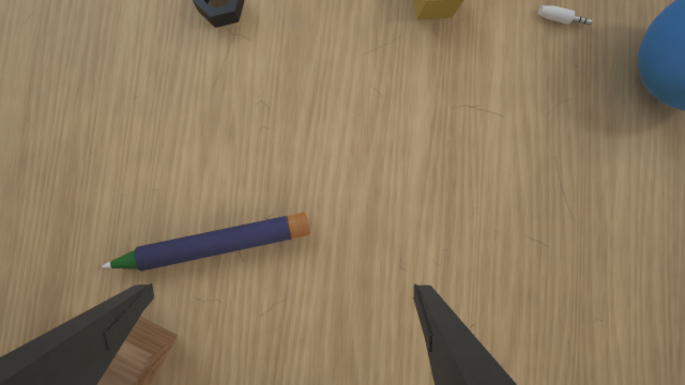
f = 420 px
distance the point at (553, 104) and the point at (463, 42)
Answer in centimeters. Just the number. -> 7.1
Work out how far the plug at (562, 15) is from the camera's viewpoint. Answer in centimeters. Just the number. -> 26.8
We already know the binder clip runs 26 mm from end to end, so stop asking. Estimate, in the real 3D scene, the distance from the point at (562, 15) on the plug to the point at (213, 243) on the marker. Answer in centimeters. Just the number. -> 25.9
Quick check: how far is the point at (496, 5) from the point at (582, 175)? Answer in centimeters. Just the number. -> 12.4
